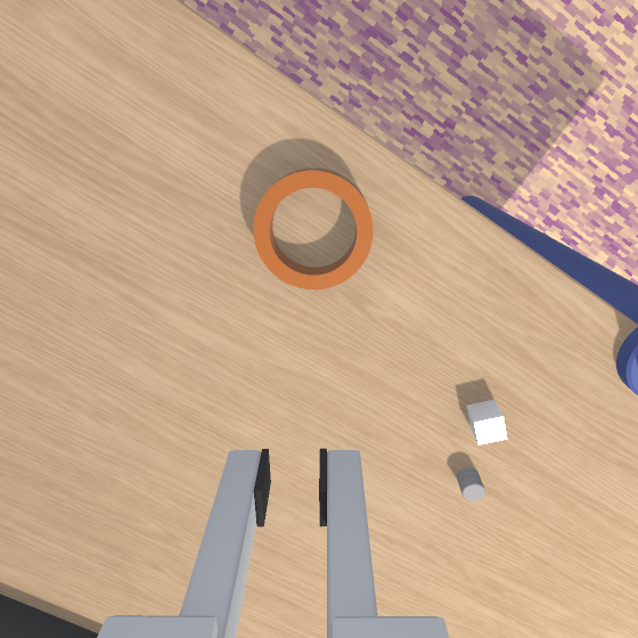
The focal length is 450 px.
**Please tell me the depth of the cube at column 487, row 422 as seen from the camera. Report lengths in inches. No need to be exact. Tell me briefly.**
Roughly 18 in from the viewpoint.

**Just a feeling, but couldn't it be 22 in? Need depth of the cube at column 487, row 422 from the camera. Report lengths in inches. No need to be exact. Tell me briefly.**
Around 18 in.

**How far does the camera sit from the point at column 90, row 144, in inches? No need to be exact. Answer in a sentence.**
That's 15 in.

